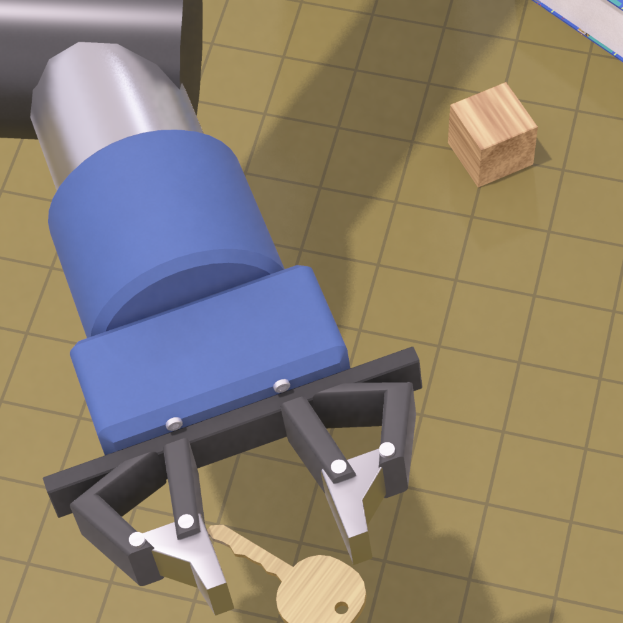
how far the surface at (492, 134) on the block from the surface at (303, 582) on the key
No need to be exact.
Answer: 33 cm
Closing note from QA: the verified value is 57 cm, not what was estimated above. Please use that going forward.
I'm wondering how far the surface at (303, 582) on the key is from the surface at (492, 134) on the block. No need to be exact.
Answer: 57 cm
